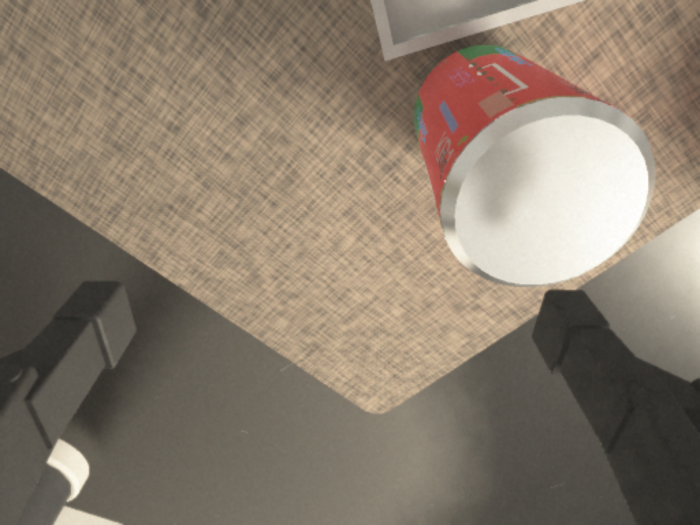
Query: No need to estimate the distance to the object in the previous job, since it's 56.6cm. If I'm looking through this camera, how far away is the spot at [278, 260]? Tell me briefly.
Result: 30.3cm, roughly.
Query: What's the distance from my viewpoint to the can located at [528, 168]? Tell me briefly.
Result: Estimated at 13.6cm.
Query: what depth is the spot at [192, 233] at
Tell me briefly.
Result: Depth: 29.4cm.
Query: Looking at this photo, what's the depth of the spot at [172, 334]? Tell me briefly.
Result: It's 34.3cm away.
